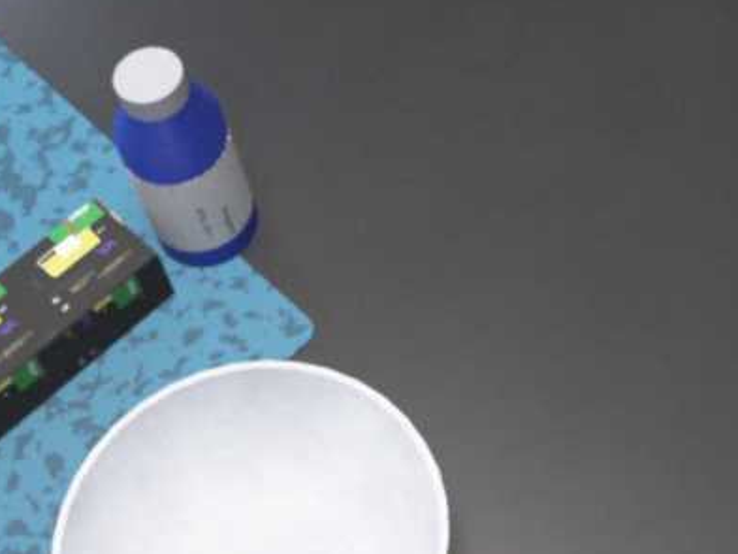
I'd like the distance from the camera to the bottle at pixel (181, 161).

Around 0.737 m.

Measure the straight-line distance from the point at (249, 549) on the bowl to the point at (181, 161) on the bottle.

It comes to 0.171 m.

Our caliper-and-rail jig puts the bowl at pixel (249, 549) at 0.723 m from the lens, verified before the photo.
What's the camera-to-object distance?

The stated value is 0.723 m.

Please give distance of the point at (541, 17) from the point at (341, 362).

Straight line: 0.221 m.

